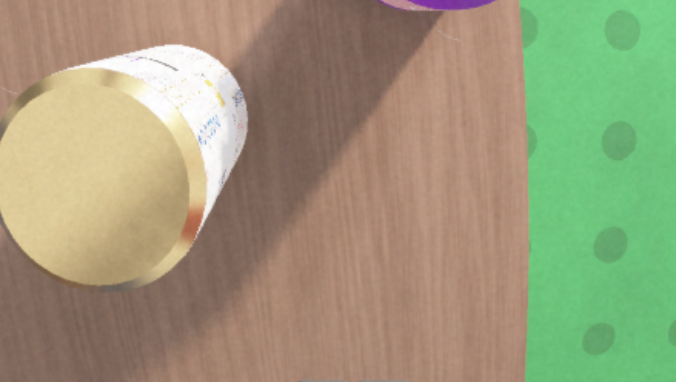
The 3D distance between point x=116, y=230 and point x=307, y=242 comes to 0.14 meters.
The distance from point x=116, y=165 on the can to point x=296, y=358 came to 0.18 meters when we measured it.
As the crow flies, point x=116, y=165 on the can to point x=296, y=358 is 0.18 meters.
